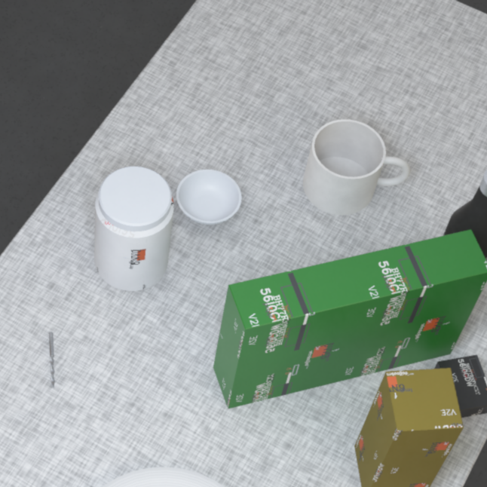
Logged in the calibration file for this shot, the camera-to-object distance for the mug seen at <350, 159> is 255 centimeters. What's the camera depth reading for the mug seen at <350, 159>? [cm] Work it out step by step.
Distance = 255.0 cm, as given
No estimate is needed, so the answer is 255.0 cm.
